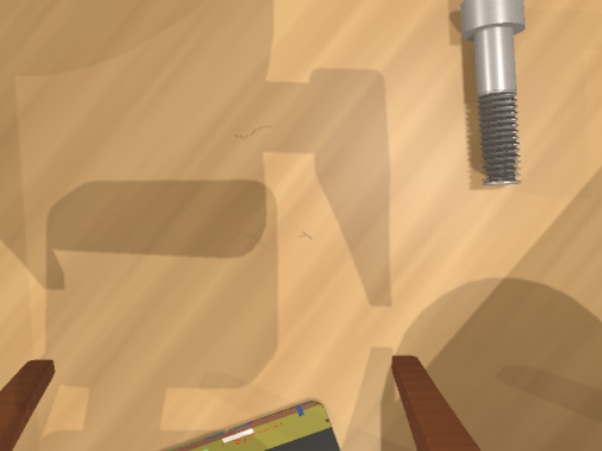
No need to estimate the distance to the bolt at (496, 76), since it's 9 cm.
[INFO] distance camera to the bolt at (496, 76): 9 cm
